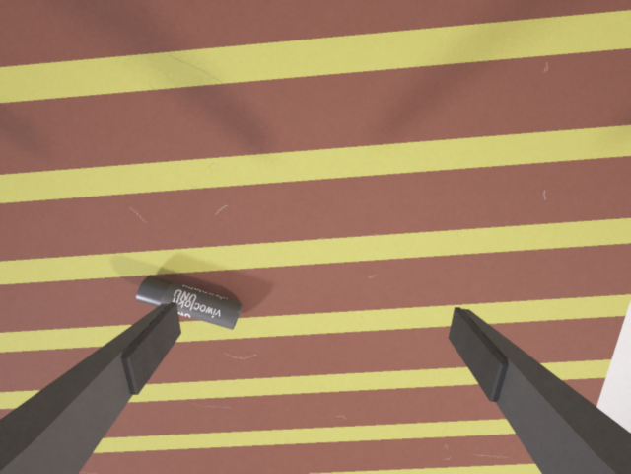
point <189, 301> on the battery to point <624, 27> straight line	22.3 centimeters.
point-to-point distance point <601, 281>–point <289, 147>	17.8 centimeters.
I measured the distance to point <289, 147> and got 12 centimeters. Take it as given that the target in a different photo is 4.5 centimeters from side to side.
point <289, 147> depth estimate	12 centimeters.
